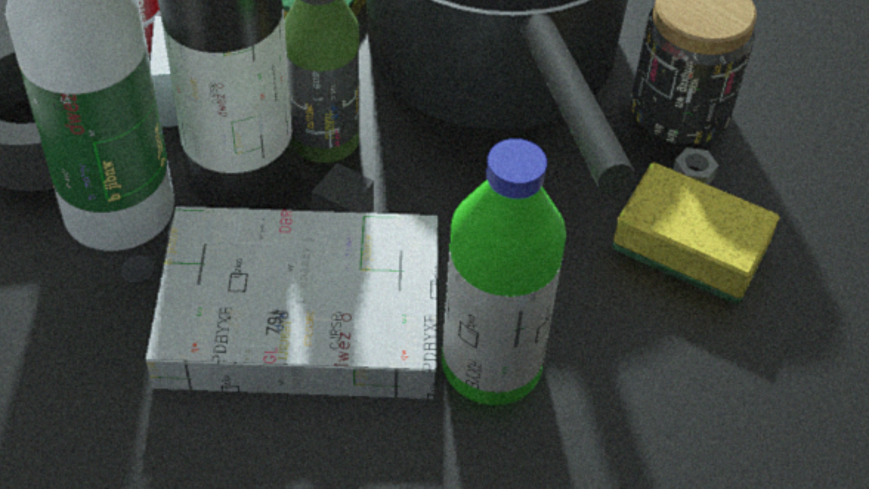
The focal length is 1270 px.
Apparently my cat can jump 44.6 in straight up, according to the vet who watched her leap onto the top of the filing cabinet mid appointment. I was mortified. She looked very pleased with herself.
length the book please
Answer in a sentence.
Along its longest axis, the book measures 6.8 in.
